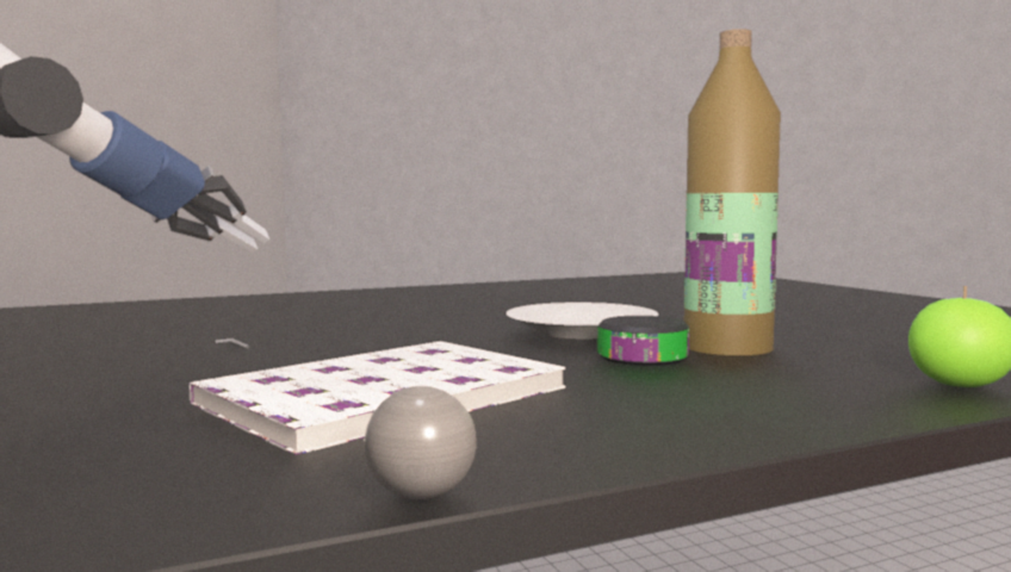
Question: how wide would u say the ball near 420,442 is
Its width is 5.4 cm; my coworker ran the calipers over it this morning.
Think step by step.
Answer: True span ~ 5.4 cm, as given
Answer: 5.4 cm
